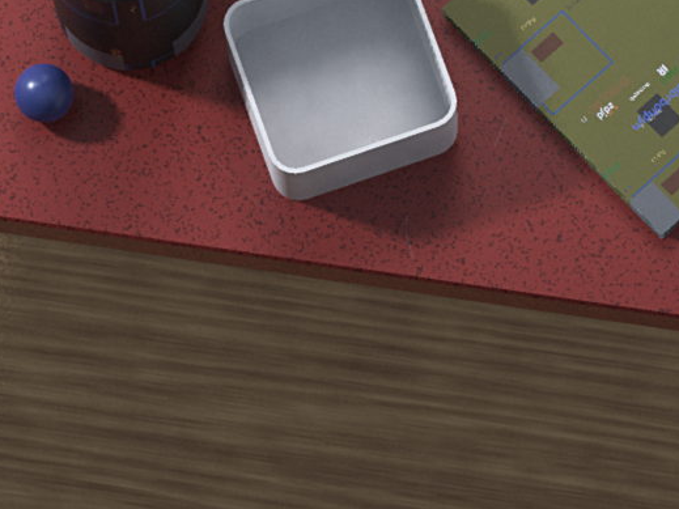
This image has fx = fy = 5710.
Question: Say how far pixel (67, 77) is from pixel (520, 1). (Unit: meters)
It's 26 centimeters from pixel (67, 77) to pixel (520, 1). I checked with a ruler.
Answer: Straight line: 0.26 meters.

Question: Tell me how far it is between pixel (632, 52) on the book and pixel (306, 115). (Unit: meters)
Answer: It comes to 0.19 meters.

